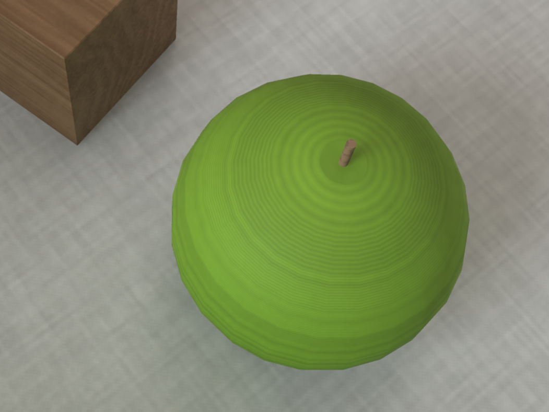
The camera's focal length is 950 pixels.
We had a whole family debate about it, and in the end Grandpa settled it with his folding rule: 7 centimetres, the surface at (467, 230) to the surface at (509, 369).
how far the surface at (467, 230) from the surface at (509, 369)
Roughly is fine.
7 centimetres.
